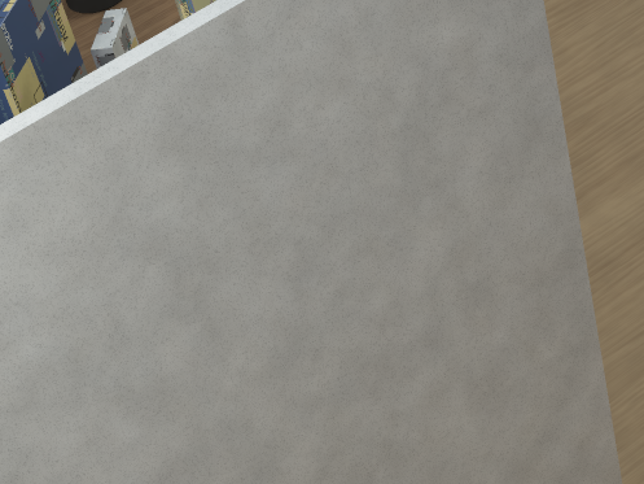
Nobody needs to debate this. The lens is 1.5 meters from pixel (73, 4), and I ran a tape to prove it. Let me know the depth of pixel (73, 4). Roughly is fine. You said it's 1.5 meters.
